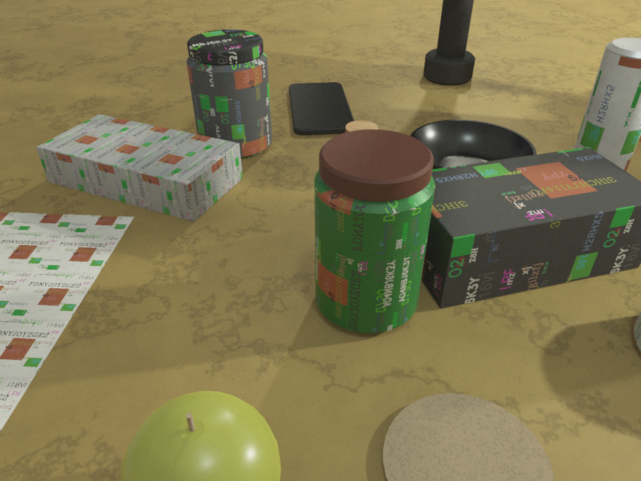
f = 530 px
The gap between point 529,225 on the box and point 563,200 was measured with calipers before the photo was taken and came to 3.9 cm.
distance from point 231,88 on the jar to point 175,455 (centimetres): 33.1
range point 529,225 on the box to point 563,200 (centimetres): 3.9
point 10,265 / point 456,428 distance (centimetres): 31.3
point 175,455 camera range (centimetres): 19.1
